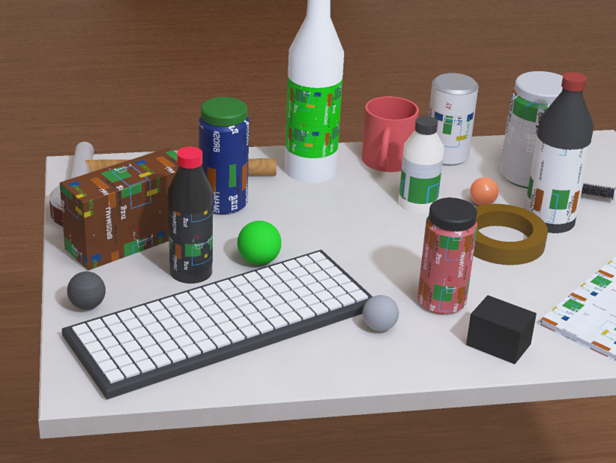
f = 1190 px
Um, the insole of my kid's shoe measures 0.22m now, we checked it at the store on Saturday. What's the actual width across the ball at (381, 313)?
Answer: approx. 0.04m
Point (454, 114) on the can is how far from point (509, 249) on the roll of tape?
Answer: approx. 0.27m
